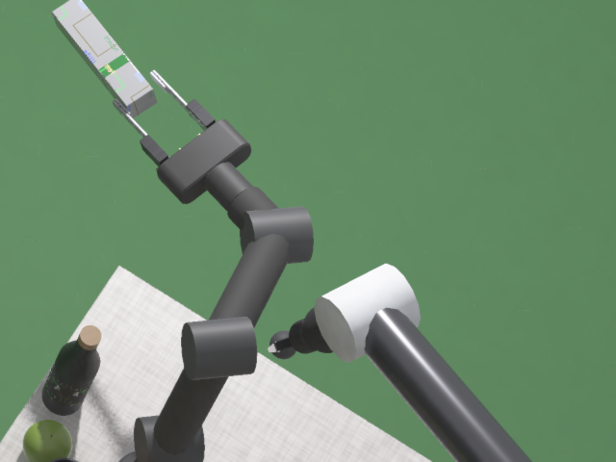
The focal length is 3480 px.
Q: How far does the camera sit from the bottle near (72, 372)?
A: 4.8 metres
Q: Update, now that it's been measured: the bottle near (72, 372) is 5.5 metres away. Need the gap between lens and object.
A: 5.5 metres
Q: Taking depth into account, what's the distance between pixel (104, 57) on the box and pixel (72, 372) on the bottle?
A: 0.5 metres
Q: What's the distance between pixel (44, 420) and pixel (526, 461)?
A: 0.9 metres
